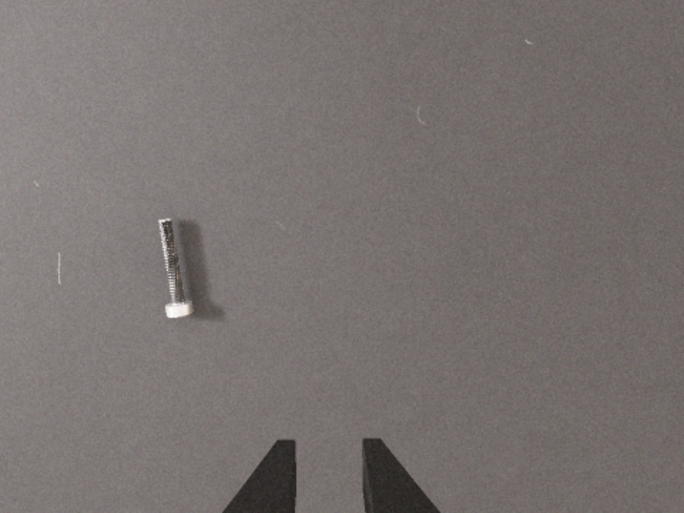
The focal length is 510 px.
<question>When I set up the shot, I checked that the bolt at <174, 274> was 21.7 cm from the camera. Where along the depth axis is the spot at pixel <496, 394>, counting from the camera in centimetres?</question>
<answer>About 22.8 cm</answer>
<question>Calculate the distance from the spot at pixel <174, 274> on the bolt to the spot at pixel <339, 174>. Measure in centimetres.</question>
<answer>About 8.2 cm</answer>
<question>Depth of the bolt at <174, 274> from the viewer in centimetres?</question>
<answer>21.7 cm</answer>
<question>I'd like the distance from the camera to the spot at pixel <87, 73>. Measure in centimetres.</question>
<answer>About 21.3 cm</answer>
